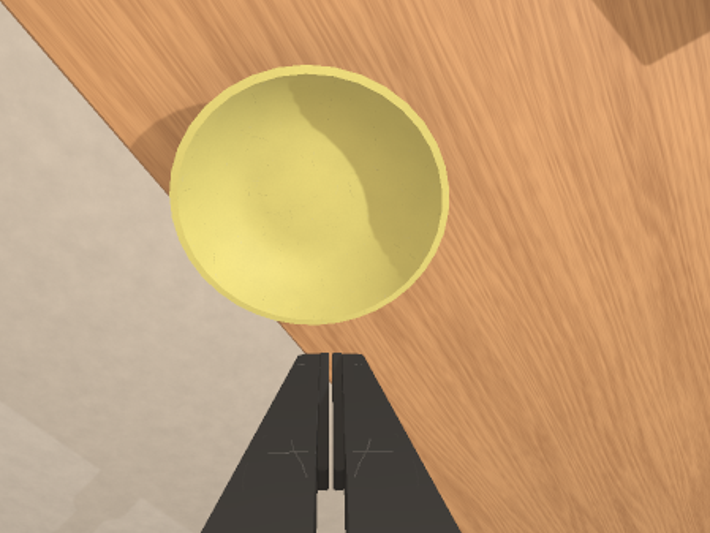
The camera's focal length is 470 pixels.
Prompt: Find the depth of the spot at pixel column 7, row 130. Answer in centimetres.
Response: Maybe 106.2 centimetres.

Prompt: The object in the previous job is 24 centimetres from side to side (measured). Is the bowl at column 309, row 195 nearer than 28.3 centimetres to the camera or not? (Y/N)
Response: Y

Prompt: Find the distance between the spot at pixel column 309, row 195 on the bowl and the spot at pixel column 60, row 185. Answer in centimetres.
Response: I get 115.7 centimetres.

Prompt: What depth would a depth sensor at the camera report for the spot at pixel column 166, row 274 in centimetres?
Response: About 127.7 centimetres.

